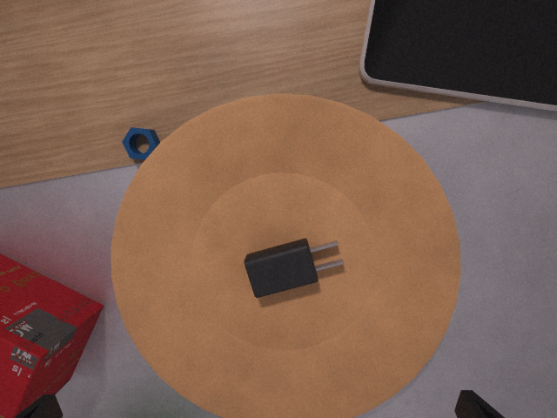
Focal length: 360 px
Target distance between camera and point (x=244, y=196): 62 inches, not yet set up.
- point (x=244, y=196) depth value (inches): 9.4
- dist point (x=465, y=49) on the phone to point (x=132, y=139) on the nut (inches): 8.2
